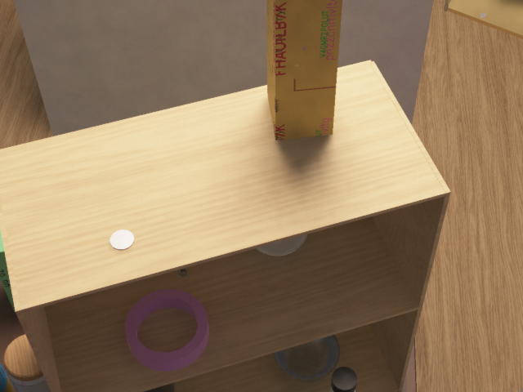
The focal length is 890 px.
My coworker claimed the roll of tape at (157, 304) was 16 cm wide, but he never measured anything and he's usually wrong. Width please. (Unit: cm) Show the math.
Depth ≈ 106.5 cm
Edge pixels: (127, 338), (208, 322)
Size in the image = √((208 - 127)² + (338 - 322)²) = 83 px
Physical size = depth · size in the image / focal length = 106.5 · 83 / 890 = 9.9 cm
